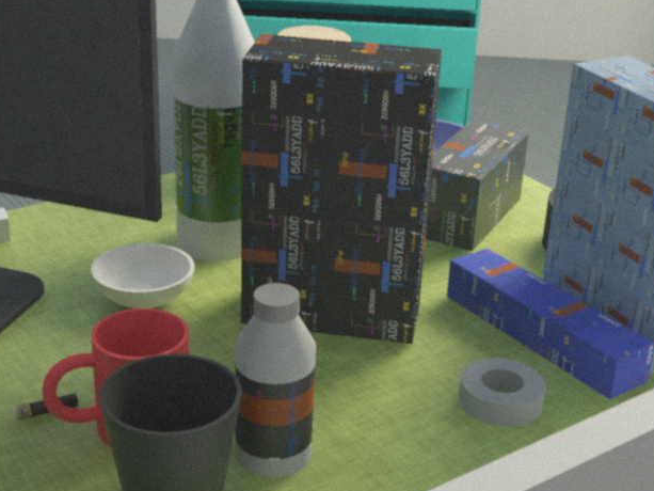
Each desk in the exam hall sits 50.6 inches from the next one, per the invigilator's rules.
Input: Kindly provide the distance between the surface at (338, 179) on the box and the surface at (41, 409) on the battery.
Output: I get 11.1 inches.
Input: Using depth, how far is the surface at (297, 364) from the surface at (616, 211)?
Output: Estimated: 12.6 inches.
